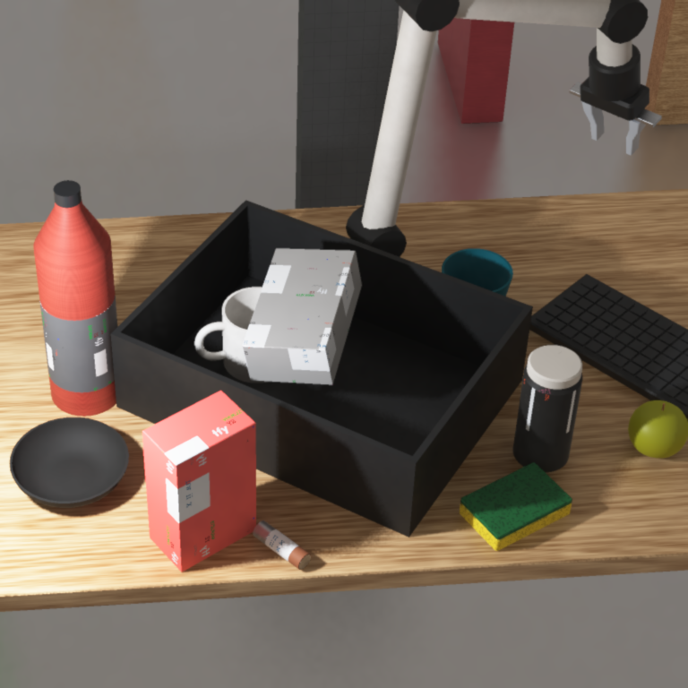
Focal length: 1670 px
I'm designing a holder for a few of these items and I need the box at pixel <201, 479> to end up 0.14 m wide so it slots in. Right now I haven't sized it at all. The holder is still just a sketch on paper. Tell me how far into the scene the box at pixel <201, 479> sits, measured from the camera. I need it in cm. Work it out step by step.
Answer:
Actual size: about 12.0 cm
Edge pixels: (146, 485), (255, 477)
Size in pixels = sqrt((255 - 146)^2 + (485 - 477)^2) = 109 px
Depth = focal length * actual size / size in pixels = 1670 * 12.0 / 109 = 183.9 cm
